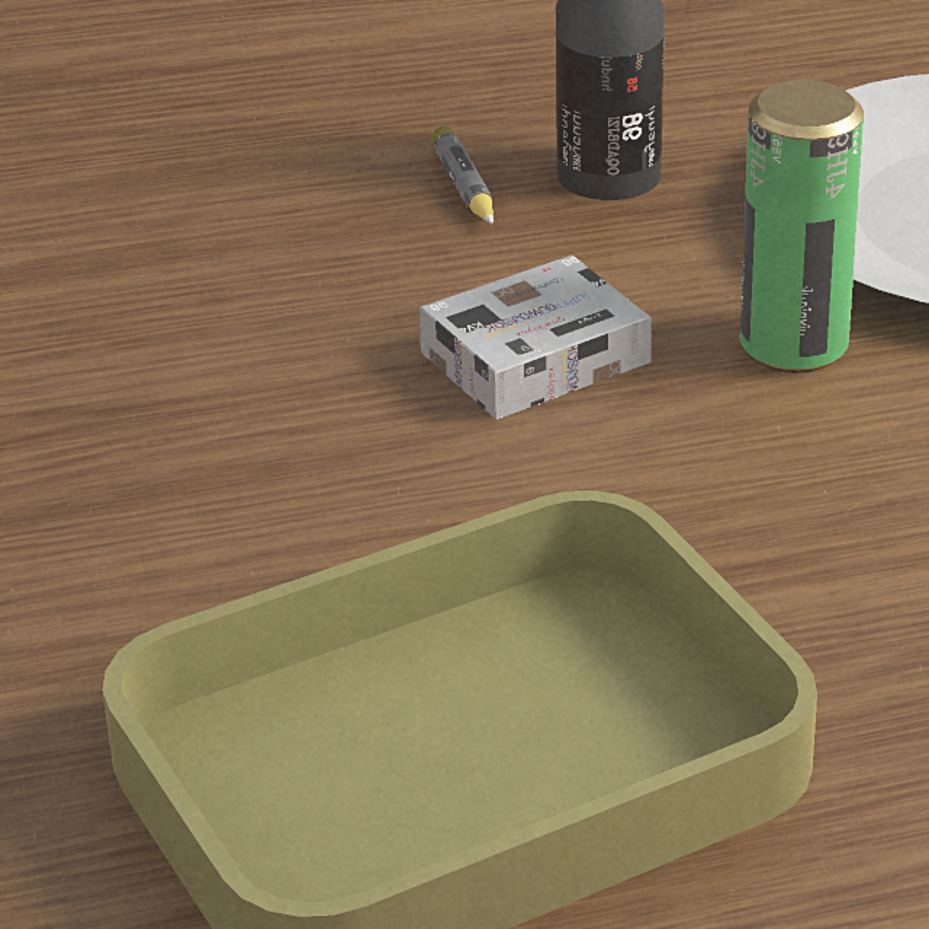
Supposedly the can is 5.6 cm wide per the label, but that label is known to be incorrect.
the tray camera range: 108.8 cm
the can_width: 5.1 cm
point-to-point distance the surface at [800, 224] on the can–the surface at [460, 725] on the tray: 30.7 cm
